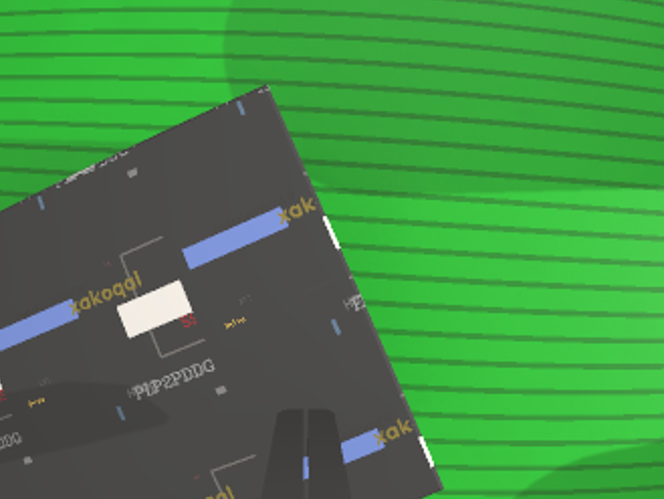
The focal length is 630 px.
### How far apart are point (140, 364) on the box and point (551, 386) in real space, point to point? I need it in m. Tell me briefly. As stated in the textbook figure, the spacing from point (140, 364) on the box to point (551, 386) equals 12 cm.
Measured in 3D, the distance from point (140, 364) on the box to point (551, 386) is 0.12 m.

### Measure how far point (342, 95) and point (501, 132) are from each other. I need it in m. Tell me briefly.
A straight line from point (342, 95) to point (501, 132) would be 0.049 m long.

